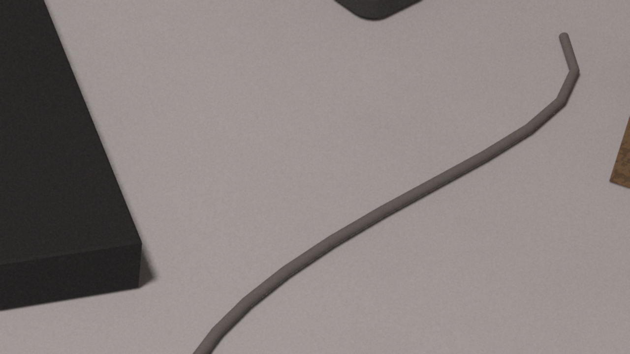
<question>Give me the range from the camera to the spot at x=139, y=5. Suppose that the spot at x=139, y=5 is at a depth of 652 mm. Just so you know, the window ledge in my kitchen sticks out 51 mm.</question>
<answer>The stated value is 652 mm.</answer>
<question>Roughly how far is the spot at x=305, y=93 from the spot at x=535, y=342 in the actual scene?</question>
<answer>134 mm</answer>
